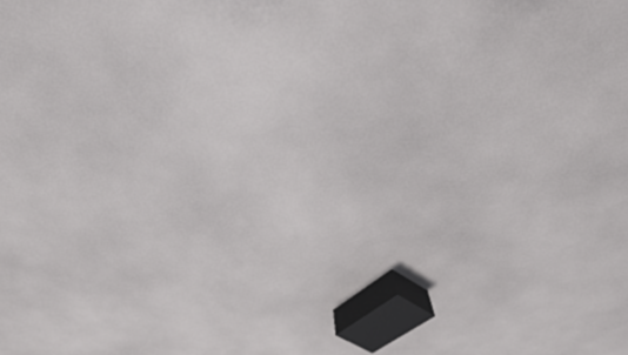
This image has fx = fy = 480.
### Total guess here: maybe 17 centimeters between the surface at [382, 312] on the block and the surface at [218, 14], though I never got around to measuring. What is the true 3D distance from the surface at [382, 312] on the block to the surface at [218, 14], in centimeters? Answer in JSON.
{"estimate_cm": 15.6}

